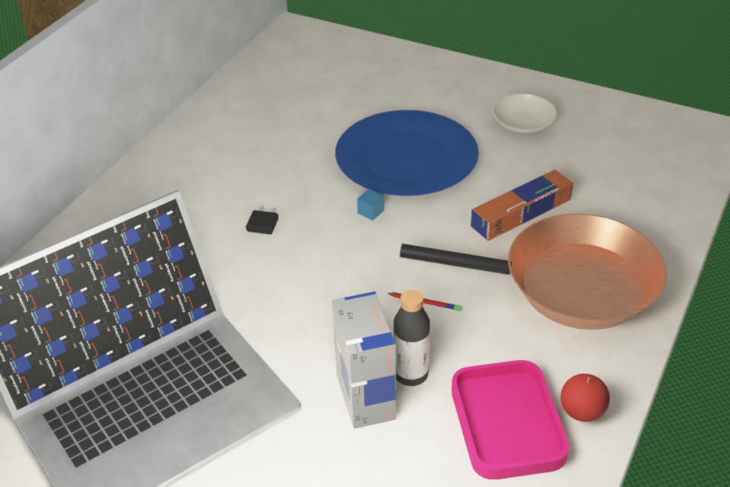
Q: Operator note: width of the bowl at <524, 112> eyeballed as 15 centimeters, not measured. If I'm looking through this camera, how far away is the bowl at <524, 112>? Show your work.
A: True size: about 11.8 cm
Edges: (493, 113), (556, 113)
Size in the image = 556 - 493 = 63 px
Focal length: about 1010 px
Distance from the camera = focal length * true size / size in the image = 1010 * 11.8 / 63 = 189.2 cm
